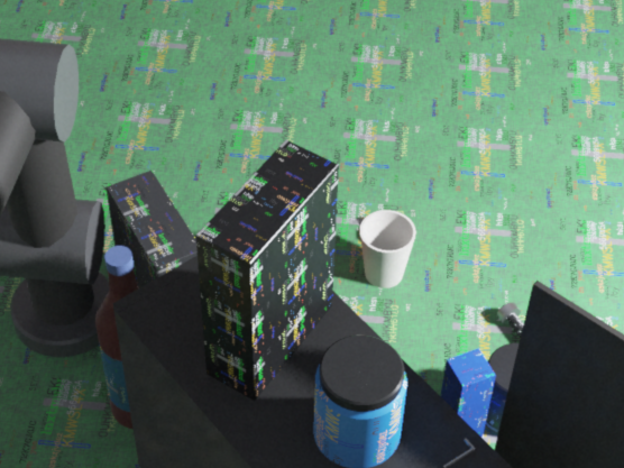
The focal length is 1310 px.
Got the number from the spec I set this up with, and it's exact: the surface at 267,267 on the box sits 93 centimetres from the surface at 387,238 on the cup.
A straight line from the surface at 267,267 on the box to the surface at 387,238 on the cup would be 93 centimetres long.
